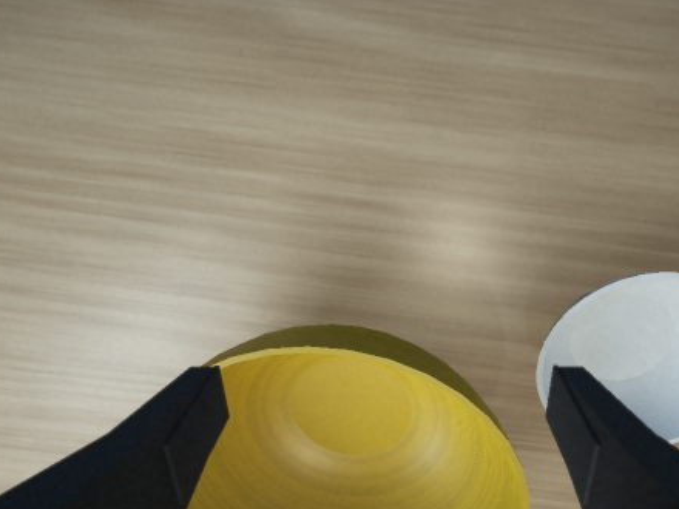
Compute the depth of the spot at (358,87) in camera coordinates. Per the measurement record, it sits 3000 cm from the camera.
About 19.8 cm, going by the photo. Is 3000 cm a typo?

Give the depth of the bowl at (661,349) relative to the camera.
Roughly 21.5 cm.

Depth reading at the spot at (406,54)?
Roughly 18.9 cm.

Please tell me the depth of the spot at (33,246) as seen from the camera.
Roughly 26.8 cm.

